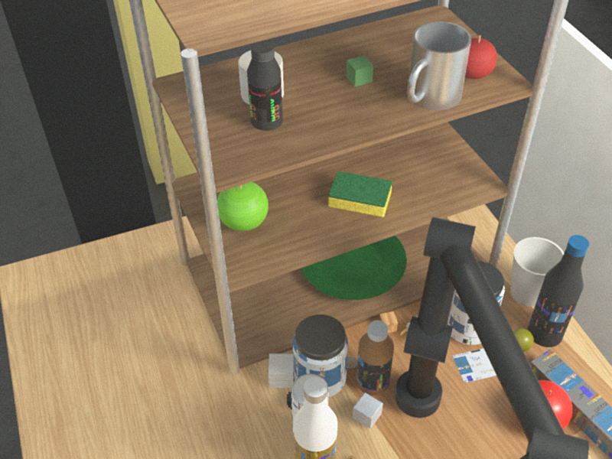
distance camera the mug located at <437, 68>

1009mm

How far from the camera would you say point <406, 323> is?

1314mm

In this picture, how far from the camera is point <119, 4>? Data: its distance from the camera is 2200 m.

2200 m can't be right. It looks like about 2153mm.

